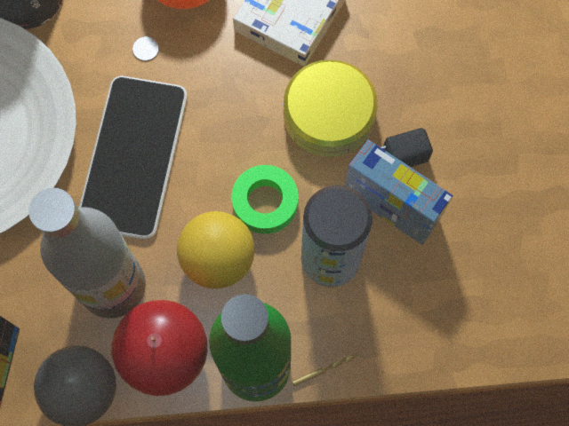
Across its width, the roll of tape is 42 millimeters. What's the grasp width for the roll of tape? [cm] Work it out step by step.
Actual span ≈ 4.2 cm (given)
So the width is 4.2 cm.
